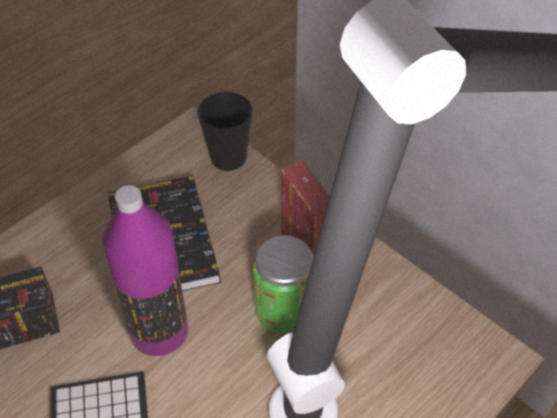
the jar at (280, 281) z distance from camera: 1062 millimeters
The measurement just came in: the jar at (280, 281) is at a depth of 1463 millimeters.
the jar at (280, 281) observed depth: 1463 millimeters
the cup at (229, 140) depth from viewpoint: 1791 millimeters
